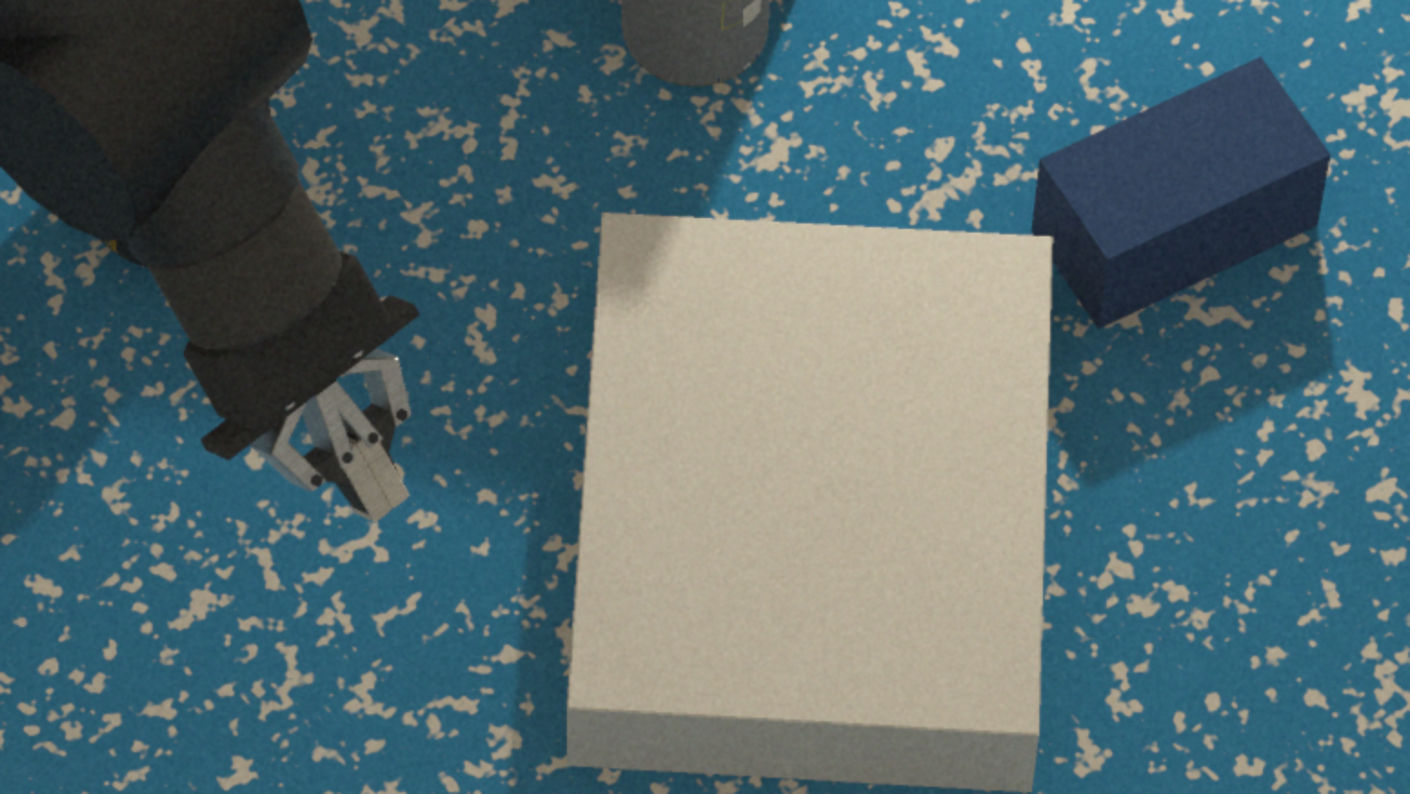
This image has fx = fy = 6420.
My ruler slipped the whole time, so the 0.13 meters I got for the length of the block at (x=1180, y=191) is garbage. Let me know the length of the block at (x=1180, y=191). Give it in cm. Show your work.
Depth ≈ 279.7 cm
Opposite edges: (1052, 252), (1312, 129)
Size in pixels = √((1312 − 1052)² + (252 − 129)²) = 288 px
Actual size = depth × size in pixels ÷ focal length = 279.7 × 288 ÷ 6420 = 12.5 cm
